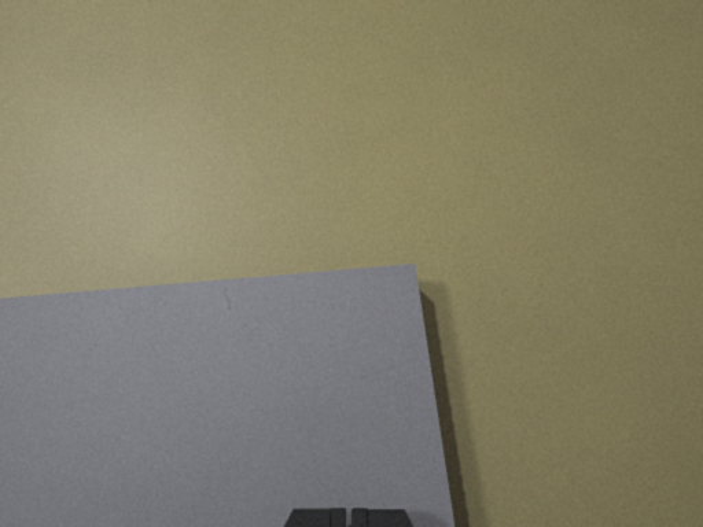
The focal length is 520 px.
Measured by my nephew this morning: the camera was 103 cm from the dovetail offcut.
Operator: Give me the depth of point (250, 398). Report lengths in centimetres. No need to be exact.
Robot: About 9 cm.
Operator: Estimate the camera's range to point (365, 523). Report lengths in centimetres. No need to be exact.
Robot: About 7 cm.
